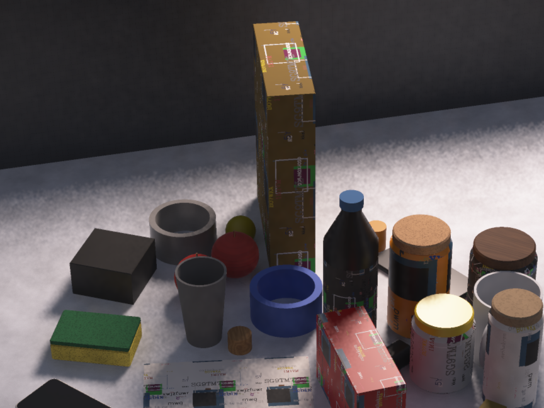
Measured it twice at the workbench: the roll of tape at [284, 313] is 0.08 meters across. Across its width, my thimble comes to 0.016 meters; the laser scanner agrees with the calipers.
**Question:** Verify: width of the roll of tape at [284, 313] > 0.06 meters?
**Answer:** yes

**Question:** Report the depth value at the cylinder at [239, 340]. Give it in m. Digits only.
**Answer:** 1.77

